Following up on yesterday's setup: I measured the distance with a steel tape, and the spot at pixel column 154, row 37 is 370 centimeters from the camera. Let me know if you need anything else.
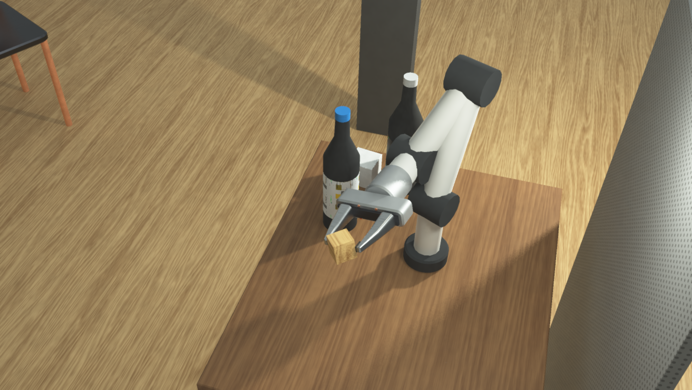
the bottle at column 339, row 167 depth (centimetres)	139
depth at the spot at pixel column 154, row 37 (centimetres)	370
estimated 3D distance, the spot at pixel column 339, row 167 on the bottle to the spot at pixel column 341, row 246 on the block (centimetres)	31.1
